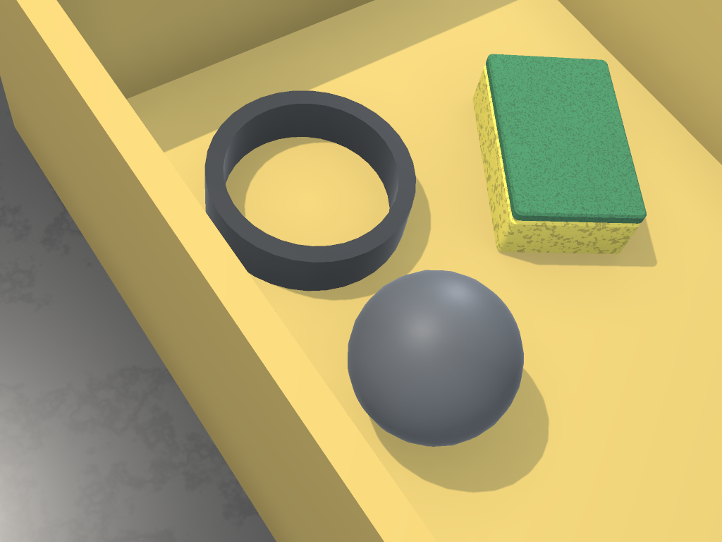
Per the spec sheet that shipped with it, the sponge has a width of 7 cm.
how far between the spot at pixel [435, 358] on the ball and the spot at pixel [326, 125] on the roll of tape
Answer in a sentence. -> Taking depth into account, the spot at pixel [435, 358] on the ball and the spot at pixel [326, 125] on the roll of tape are 16 cm apart.
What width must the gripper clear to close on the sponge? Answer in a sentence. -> The physical width of the sponge comes out to 7 cm.
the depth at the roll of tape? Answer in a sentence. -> In camera coordinates, the roll of tape has a depth of 46 cm.
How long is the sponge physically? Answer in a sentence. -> The span of the sponge along its longest direction is 10 cm.
